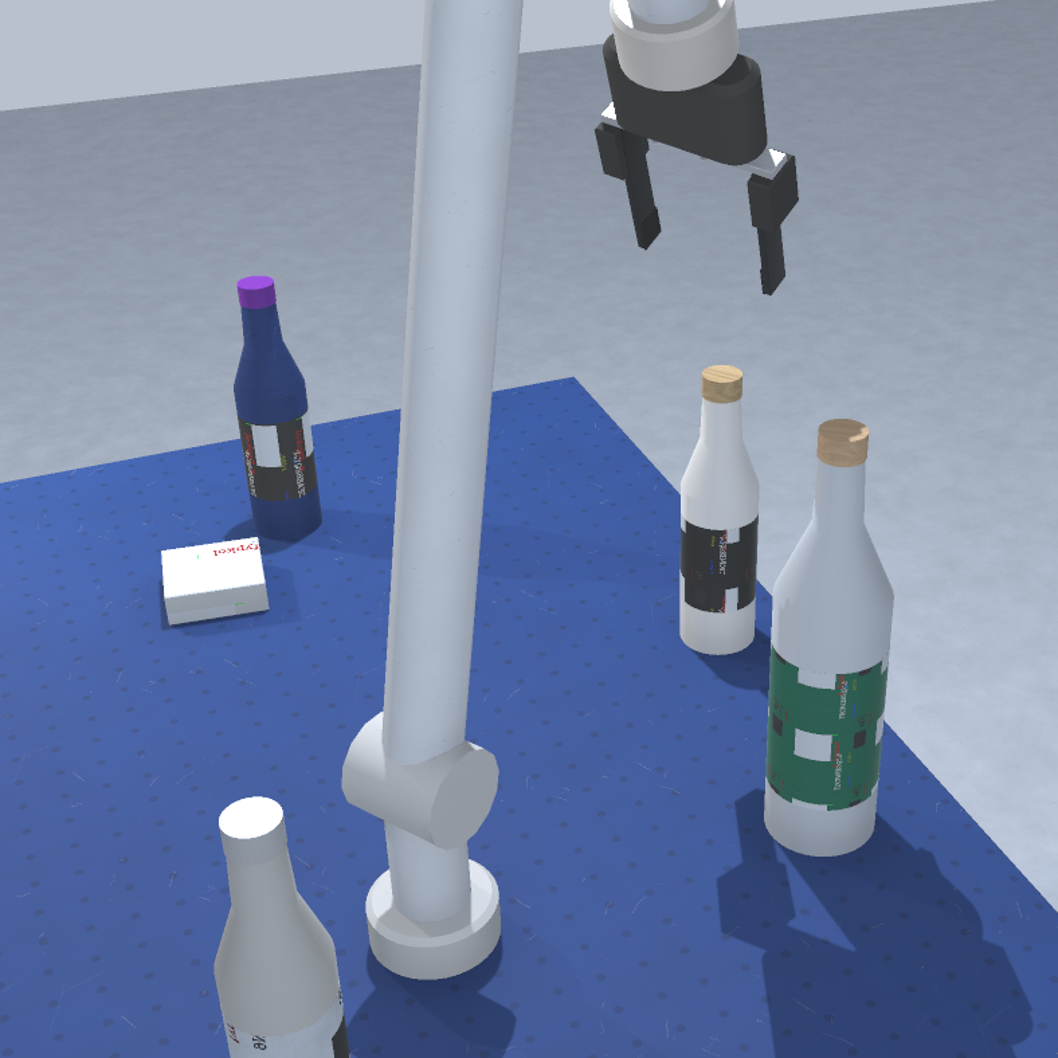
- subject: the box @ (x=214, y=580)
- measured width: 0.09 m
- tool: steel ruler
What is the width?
0.09 m
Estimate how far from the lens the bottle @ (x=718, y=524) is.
1.41 m
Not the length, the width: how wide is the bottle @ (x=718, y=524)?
0.07 m
